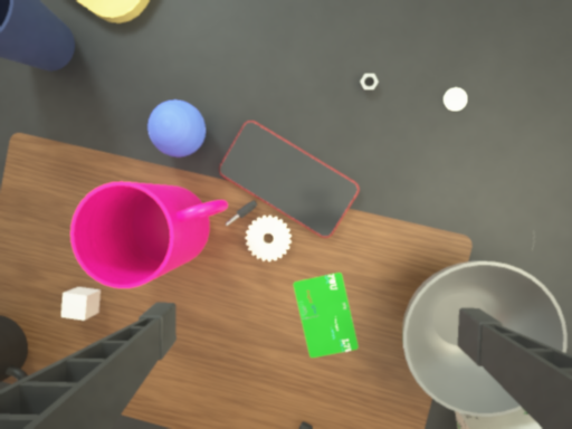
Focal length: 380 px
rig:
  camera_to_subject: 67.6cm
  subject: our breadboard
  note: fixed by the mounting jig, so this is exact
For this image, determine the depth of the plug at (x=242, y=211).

40.8cm

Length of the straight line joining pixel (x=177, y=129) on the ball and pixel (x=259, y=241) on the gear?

14.2cm

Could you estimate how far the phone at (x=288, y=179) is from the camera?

40.4cm

